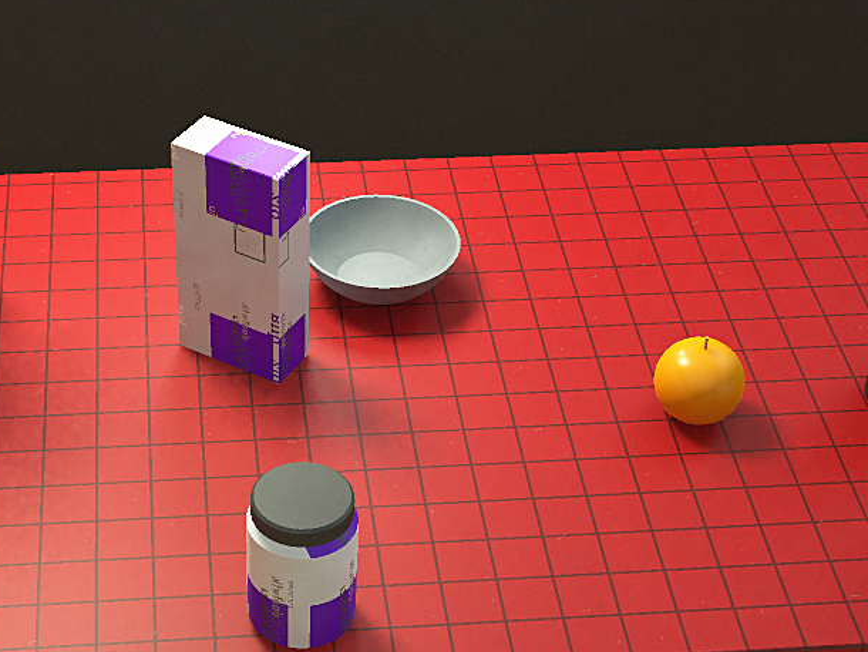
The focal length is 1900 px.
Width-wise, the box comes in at 0.098 m.
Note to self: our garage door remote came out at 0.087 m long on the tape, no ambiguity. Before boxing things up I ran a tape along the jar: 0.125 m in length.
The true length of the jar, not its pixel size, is 0.125 m.
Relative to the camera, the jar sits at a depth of 1.227 m.
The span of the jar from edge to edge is 0.072 m.
